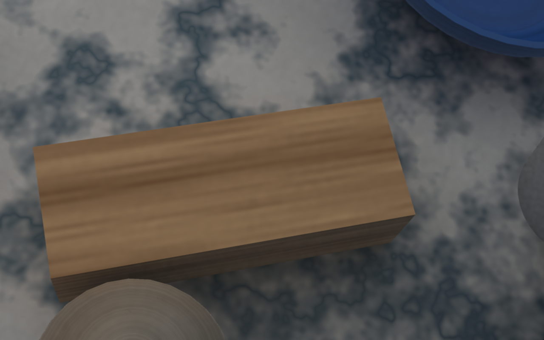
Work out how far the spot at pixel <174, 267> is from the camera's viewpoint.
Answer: 31.3 cm
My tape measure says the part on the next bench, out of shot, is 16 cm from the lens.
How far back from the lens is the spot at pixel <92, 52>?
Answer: 36.4 cm
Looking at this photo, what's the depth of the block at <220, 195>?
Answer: 31.1 cm
